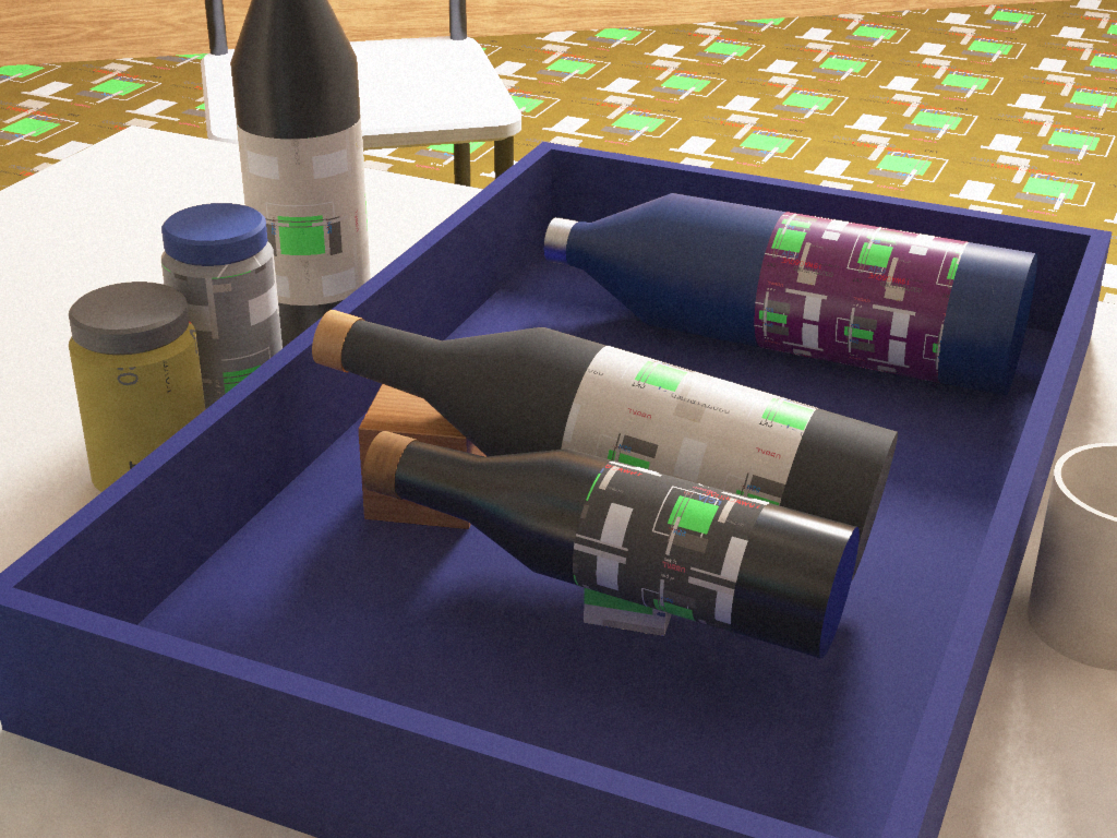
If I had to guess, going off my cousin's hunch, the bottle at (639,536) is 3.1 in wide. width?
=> 2.3 in.
